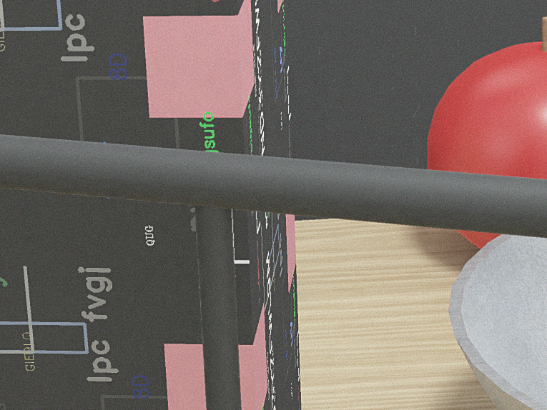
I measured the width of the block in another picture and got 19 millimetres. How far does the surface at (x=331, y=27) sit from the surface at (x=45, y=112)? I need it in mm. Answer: About 622 millimetres apart.
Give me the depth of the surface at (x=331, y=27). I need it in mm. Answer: It's 931 millimetres away.
